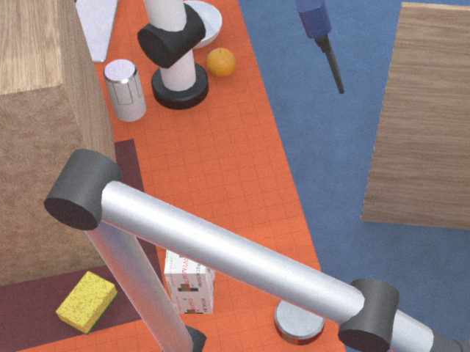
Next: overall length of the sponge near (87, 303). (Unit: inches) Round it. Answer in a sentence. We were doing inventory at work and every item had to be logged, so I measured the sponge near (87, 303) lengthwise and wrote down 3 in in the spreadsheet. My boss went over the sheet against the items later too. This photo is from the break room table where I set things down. It's 3 in long.
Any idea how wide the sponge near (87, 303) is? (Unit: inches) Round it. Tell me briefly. 2 in
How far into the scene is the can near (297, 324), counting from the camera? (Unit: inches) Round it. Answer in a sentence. That's 36 in.
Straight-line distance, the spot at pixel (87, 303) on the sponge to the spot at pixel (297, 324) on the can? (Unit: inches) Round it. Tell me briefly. Straight line: 12 in.
